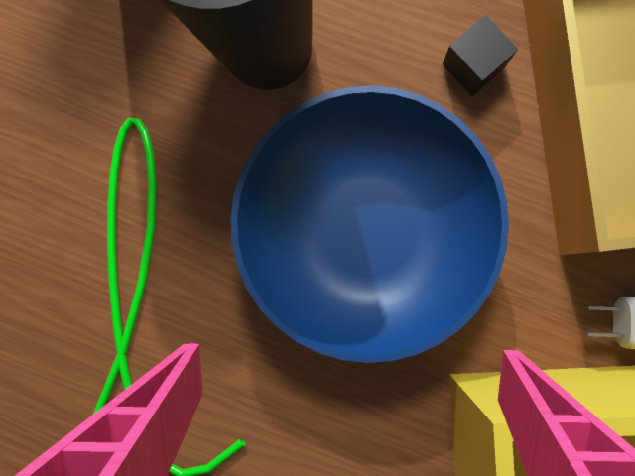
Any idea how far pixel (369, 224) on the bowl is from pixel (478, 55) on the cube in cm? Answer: Roughly 10 centimetres
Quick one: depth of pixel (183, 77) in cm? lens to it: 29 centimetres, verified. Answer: 29 centimetres
